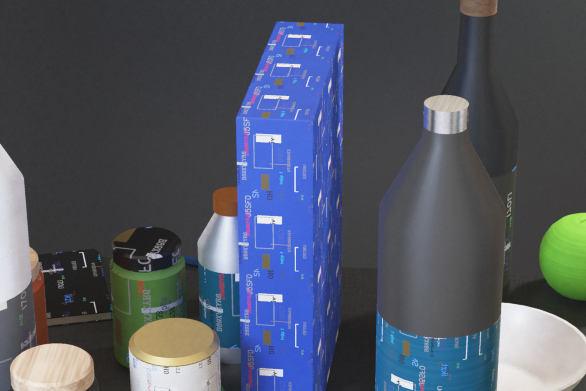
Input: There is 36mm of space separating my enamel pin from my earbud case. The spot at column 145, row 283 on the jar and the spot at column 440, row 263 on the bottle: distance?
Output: 324mm
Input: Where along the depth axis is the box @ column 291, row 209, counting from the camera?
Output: 1236mm
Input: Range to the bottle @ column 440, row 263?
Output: 1147mm
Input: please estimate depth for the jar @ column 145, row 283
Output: 1384mm
